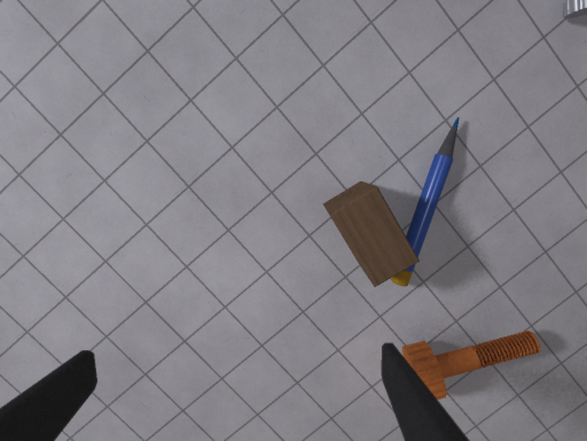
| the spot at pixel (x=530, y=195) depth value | 259 millimetres |
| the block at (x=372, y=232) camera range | 211 millimetres |
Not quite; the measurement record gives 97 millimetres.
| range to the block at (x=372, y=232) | 97 millimetres |
